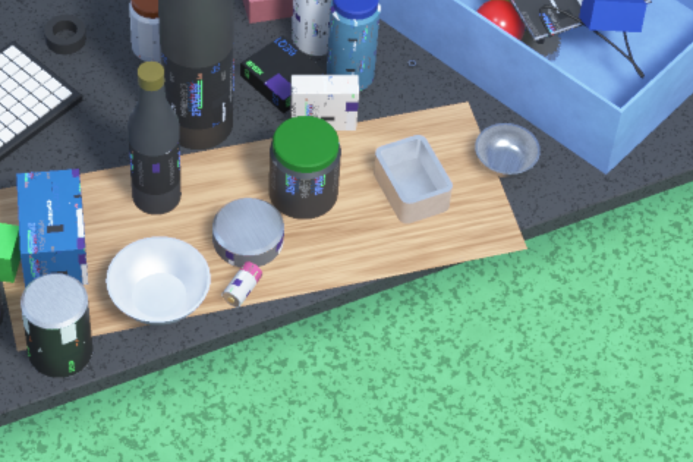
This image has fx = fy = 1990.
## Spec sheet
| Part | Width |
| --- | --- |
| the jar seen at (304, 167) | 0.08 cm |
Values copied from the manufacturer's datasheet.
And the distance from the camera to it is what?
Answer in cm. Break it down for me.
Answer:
0.08 cm can't be right, so I'll go by the picture.
Real size ≈ 8.1 cm
Endpoints: (271, 166), (339, 169)
Size in the image = sqrt((339 - 271)^2 + (169 - 166)^2) = 68 px
Depth = focal length * real size / size in the image = 1990 * 8.1 / 68 = 237.0 cm
